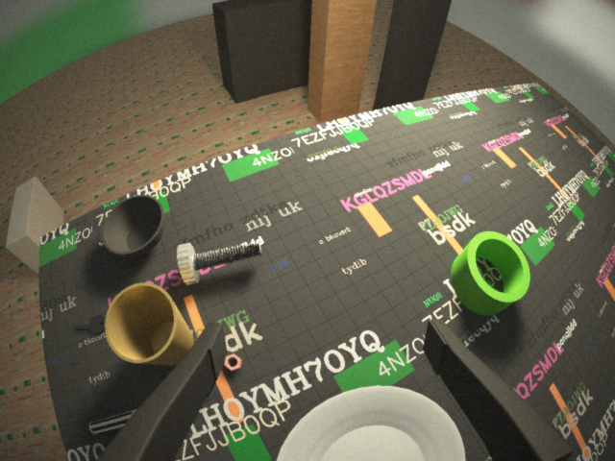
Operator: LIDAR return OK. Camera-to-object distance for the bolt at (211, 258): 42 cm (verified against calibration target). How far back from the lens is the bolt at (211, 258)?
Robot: 42 cm
